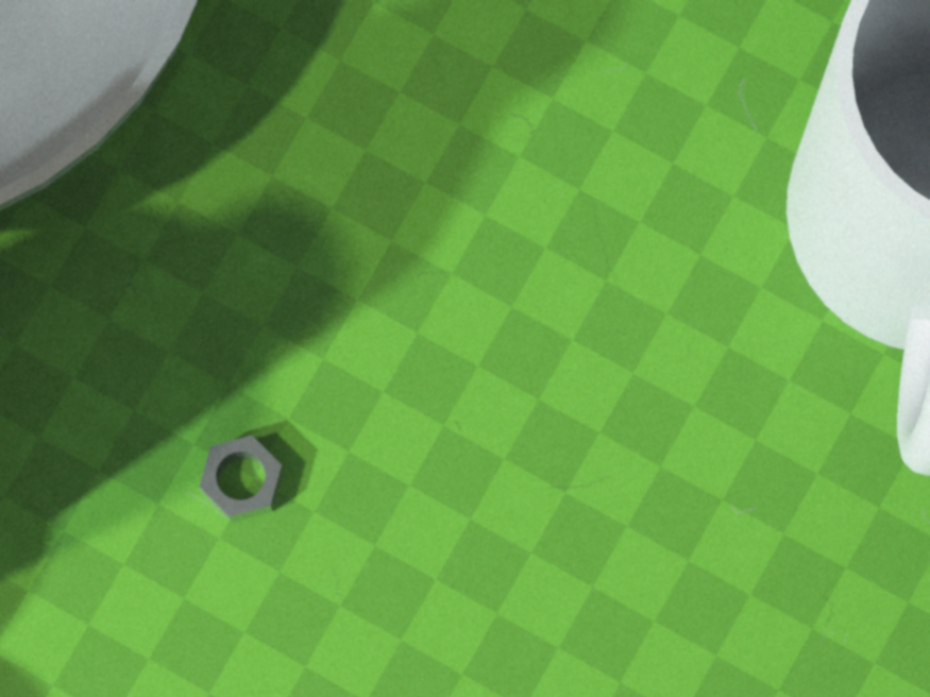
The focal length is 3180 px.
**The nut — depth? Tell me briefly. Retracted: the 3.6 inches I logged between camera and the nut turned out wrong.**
The nut sits about 27.2 inches away.

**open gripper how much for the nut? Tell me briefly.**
0.8 inches, roughly.

